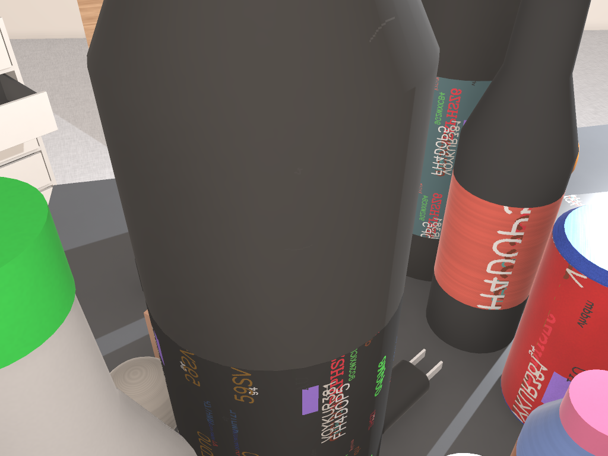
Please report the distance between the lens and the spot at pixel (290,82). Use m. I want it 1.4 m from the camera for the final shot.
It's roughly 0.107 m from the lens.
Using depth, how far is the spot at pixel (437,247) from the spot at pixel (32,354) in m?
~0.329 m
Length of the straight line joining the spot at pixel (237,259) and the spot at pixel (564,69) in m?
Straight line: 0.201 m.
